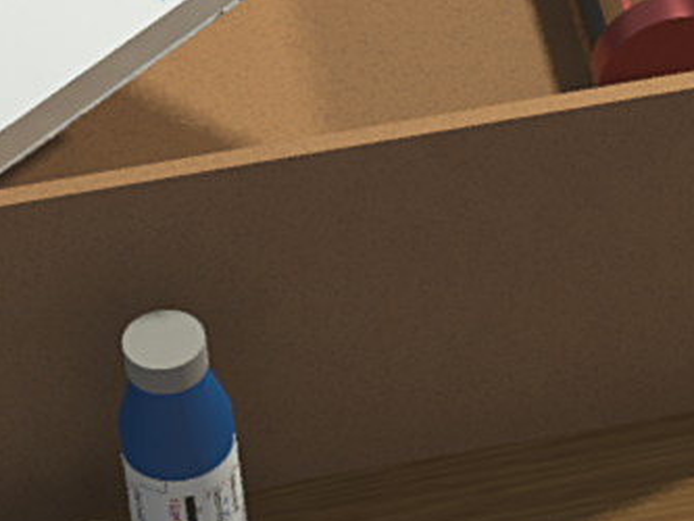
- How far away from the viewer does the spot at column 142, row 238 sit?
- About 1.83 meters
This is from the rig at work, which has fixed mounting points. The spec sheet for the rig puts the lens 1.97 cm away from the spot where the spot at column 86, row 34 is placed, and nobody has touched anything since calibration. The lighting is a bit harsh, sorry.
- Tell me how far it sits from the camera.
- About 1.97 meters, going by the photo. Is 1.97 cm a typo?
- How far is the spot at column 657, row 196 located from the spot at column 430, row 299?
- About 0.09 meters
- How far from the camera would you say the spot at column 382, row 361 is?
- About 1.9 meters
